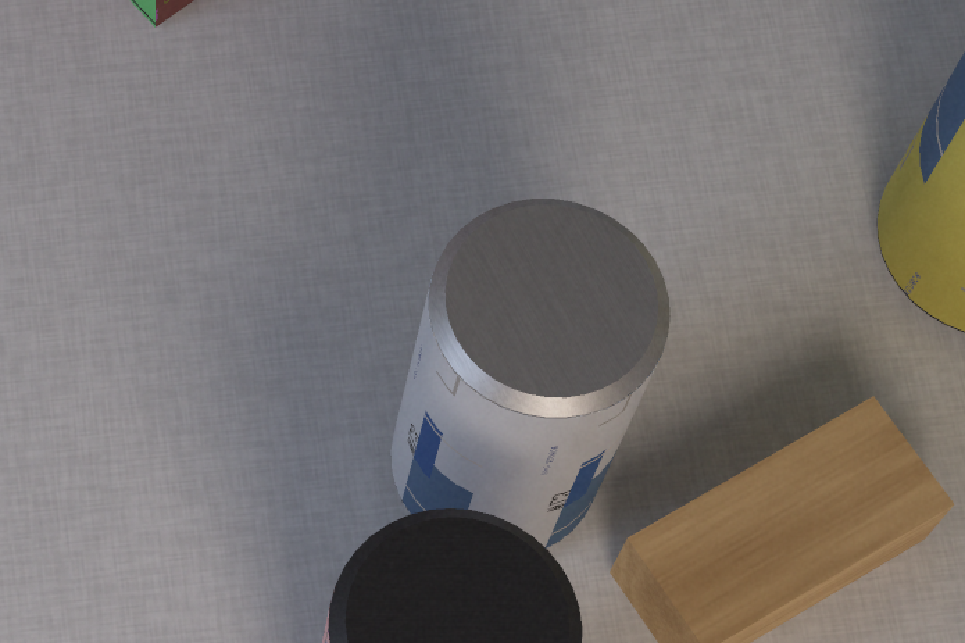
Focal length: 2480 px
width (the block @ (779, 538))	1.8 in
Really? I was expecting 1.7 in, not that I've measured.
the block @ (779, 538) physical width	1.8 in
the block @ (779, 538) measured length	3.8 in
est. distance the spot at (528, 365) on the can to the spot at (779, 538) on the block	5 in
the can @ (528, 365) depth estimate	26.2 in
